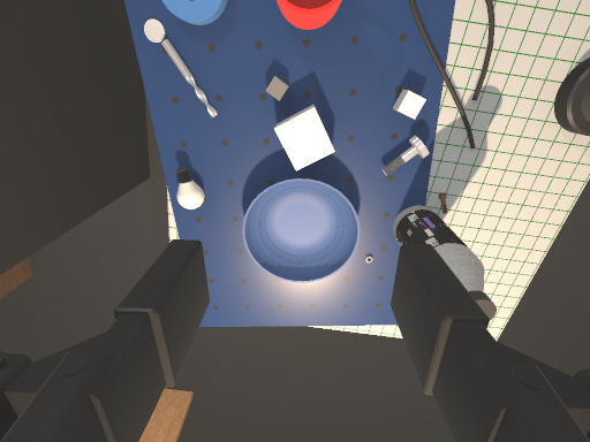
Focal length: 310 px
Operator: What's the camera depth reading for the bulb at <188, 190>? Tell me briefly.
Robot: Roughly 396 millimeters.
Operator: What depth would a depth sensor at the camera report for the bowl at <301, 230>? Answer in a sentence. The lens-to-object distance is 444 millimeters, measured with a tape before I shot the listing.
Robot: No need to estimate: it's 444 millimeters.
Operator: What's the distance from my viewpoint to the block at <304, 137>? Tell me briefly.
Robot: 354 millimeters.
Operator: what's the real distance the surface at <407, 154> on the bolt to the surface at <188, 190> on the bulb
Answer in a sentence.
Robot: It comes to 279 millimeters.
